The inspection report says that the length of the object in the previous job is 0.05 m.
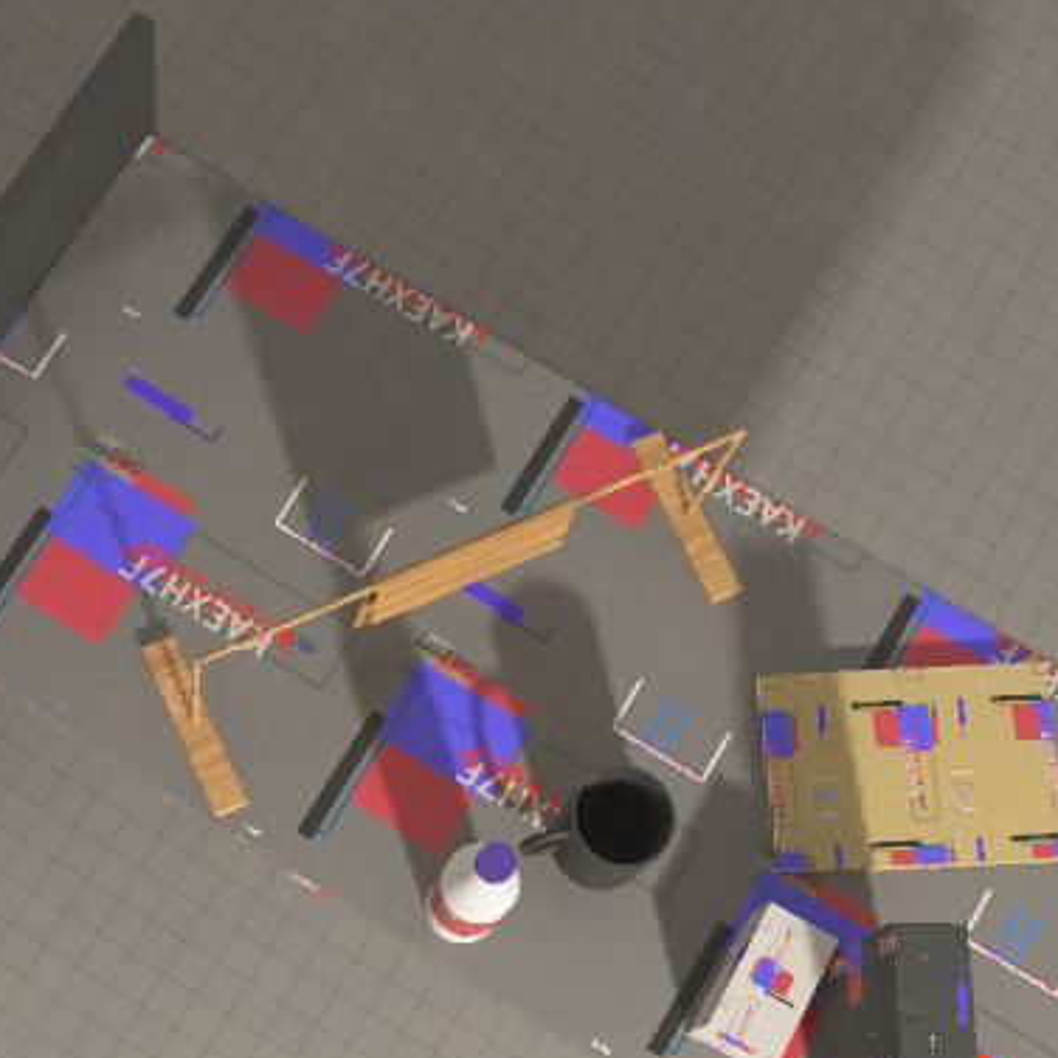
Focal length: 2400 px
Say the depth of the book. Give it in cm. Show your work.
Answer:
True span ≈ 24.9 cm
Edges: (768, 775), (1057, 760)
Span in the image = √((1057 - 768)² + (775 - 760)²) = 289 px
Depth = focal length × true span / span in the image = 2400 × 24.9 / 289 = 206.8 cm
